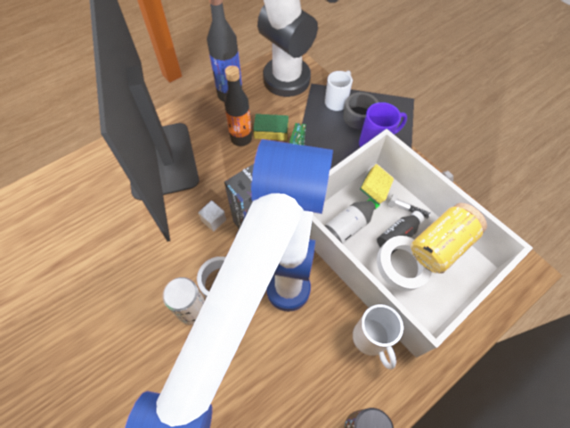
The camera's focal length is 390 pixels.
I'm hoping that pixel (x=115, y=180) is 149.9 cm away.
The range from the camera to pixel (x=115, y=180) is 100.4 cm.
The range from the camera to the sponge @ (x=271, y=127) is 104.7 cm.
